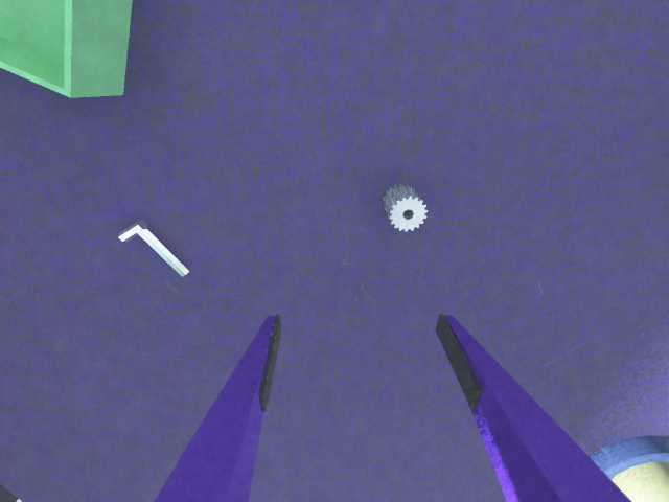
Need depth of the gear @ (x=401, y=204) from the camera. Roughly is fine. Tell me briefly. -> Maybe 15 cm.
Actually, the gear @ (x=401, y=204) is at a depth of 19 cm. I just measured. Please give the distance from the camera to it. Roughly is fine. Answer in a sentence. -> The depth is 19 cm.
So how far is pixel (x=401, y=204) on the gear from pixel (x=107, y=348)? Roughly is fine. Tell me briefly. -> 32 cm
